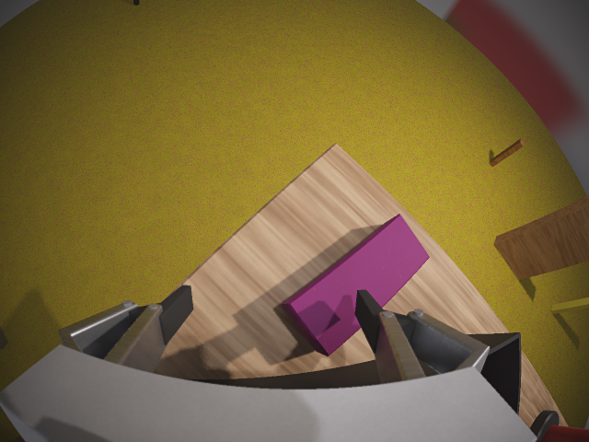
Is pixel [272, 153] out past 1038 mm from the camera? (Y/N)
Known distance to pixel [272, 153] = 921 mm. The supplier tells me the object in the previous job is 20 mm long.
N
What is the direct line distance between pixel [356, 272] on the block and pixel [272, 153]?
Straight line: 849 mm.
